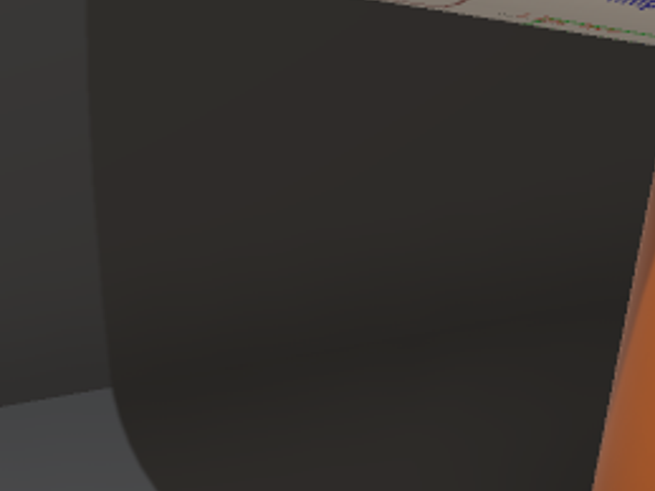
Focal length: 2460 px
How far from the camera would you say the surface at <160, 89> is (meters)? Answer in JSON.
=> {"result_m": 0.496}
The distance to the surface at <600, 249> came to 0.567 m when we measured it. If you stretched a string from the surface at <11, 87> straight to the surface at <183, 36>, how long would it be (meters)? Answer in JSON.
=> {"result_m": 0.036}
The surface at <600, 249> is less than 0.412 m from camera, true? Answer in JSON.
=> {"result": false}
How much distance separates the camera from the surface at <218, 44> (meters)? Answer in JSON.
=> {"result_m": 0.494}
